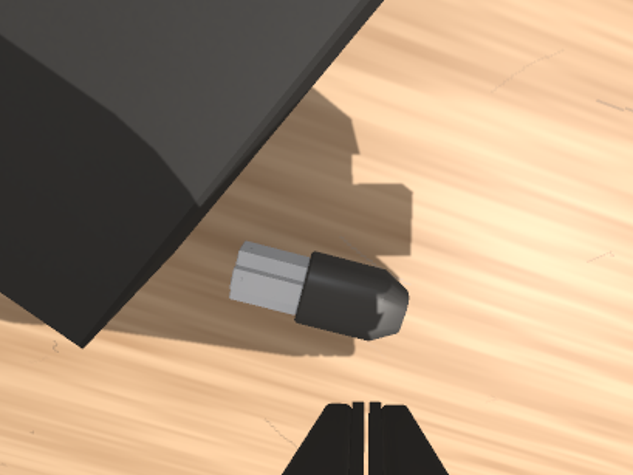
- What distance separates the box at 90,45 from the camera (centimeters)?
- 7 centimeters, roughly.
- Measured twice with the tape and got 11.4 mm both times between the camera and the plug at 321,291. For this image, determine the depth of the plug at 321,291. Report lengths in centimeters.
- That 11.4 mm doesn't fit this picture. I'd estimate 11.4 centimeters.
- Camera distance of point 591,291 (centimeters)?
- Its depth is about 12.3 centimeters.
